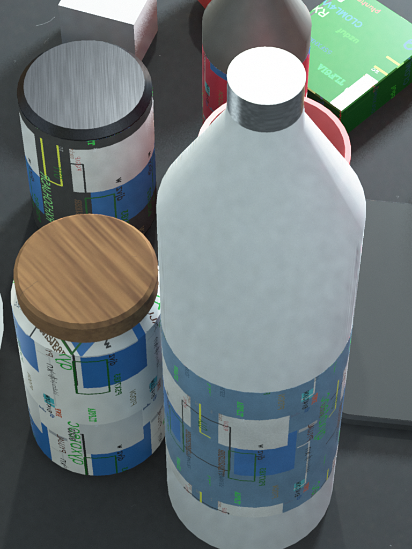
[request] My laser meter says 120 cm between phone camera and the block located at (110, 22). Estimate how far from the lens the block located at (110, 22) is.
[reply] Based on your figure, 120 cm.
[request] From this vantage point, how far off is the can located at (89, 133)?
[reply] 102.8 cm from the camera.
